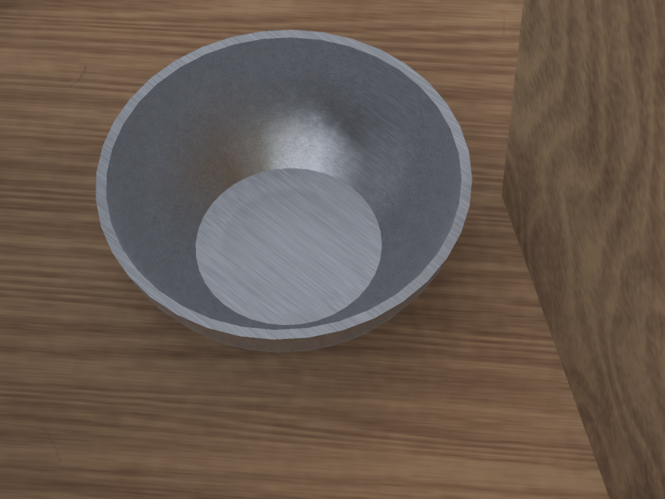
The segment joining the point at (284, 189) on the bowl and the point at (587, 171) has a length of 13 centimetres.
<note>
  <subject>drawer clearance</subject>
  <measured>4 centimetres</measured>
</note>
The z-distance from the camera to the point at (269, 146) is 54 centimetres.
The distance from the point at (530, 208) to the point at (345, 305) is 6 centimetres.
